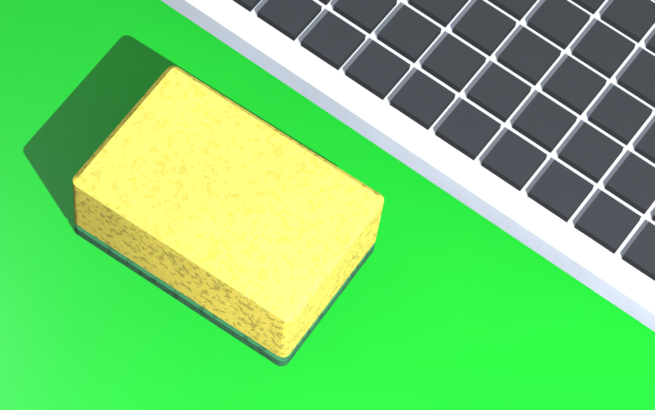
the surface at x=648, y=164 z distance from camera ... 72.2 centimetres
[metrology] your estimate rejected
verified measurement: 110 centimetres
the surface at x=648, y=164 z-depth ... 110 centimetres
